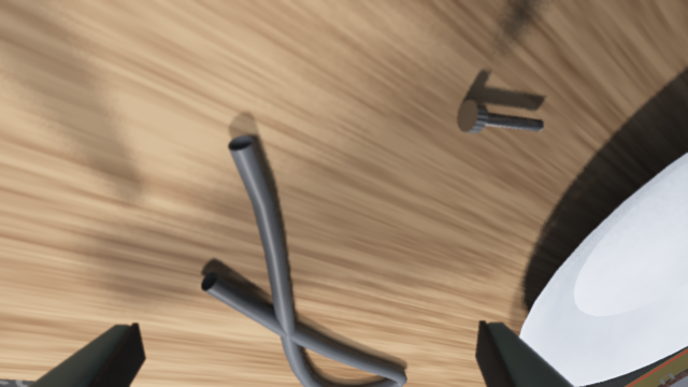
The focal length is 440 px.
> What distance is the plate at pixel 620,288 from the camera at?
9.3 inches
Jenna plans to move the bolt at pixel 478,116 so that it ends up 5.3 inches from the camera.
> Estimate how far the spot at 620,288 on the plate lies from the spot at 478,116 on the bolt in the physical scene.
6.8 inches
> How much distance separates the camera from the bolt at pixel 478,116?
4.9 inches
